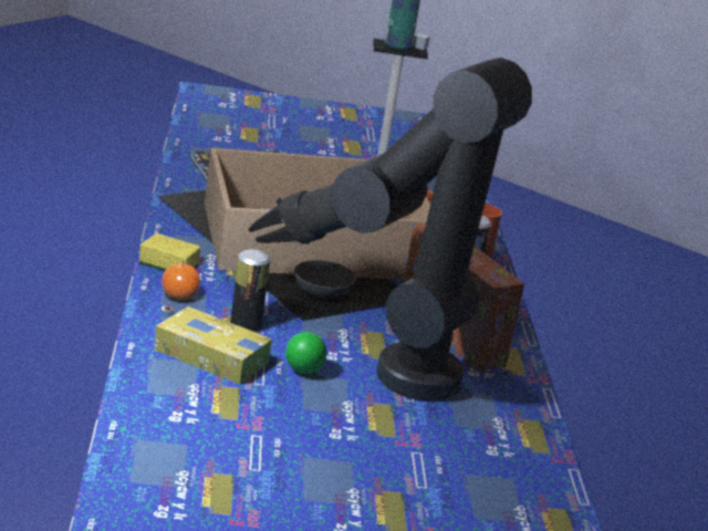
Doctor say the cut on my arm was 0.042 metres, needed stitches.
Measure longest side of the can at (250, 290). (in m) 0.13
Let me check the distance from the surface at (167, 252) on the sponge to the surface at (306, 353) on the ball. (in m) 0.41
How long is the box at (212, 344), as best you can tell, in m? 0.18
